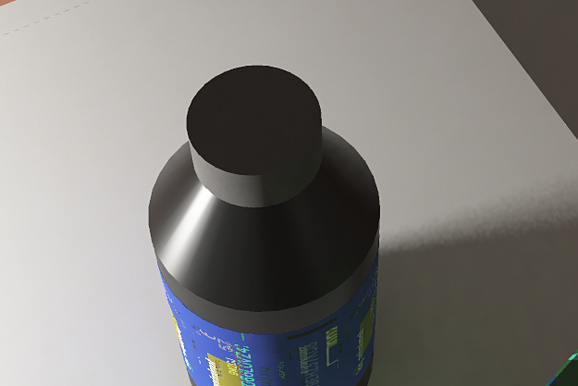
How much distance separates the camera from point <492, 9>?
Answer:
0.53 m
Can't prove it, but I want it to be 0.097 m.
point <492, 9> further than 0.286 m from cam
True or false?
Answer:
True
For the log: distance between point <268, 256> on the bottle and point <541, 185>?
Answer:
0.151 m
